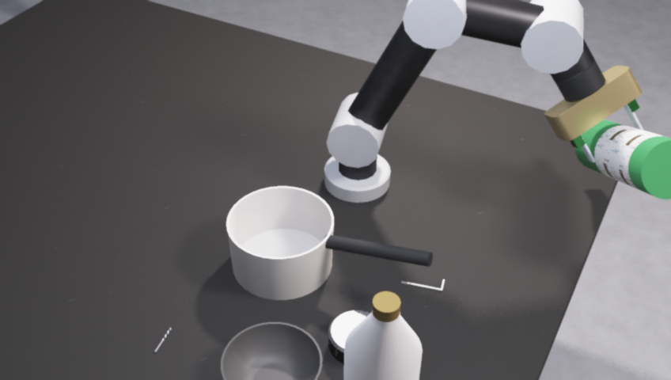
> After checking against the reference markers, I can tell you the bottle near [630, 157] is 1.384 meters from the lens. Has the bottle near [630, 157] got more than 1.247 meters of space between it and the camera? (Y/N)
Y
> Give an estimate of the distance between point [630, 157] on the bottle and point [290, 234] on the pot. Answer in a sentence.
The 3D distance between point [630, 157] on the bottle and point [290, 234] on the pot comes to 0.649 meters.
